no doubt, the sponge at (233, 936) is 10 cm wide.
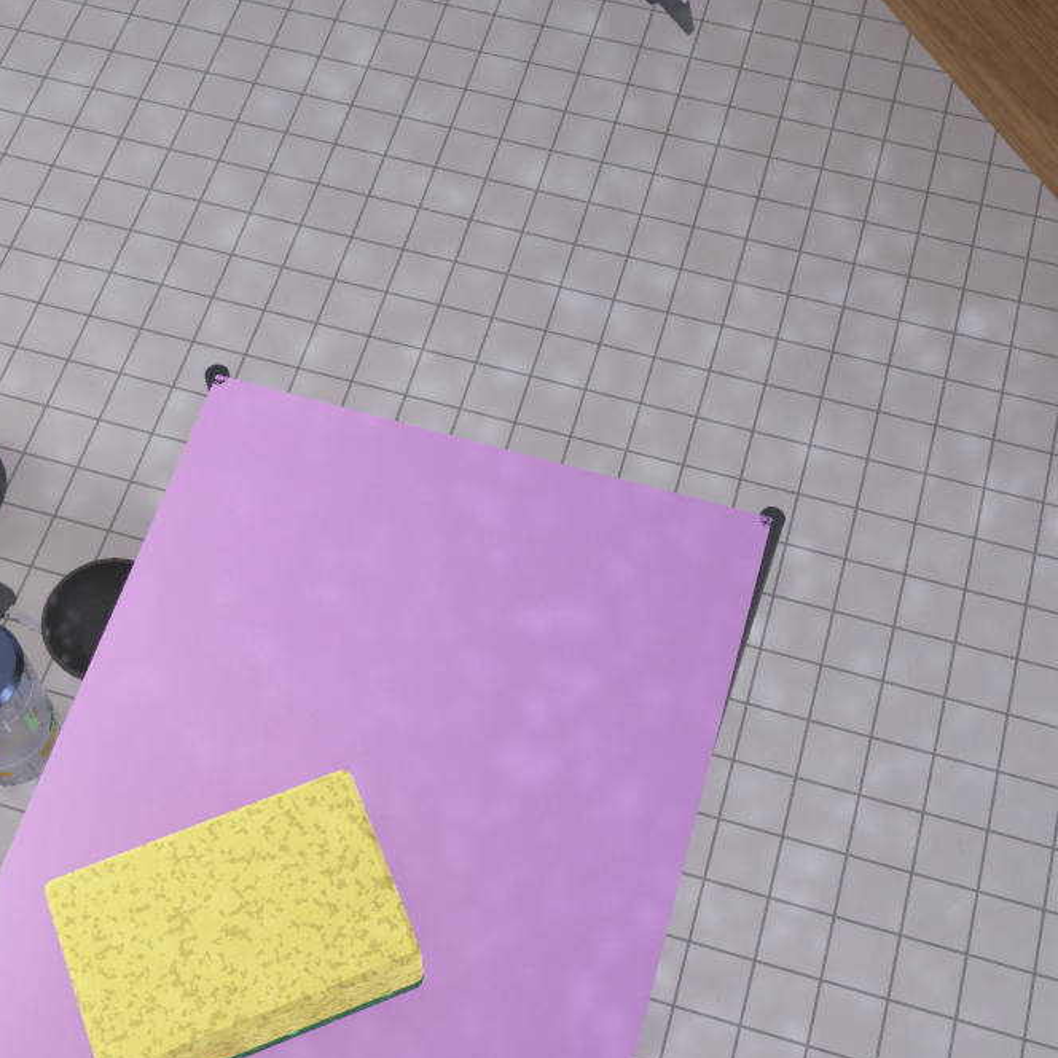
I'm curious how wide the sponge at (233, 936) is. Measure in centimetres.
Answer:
10
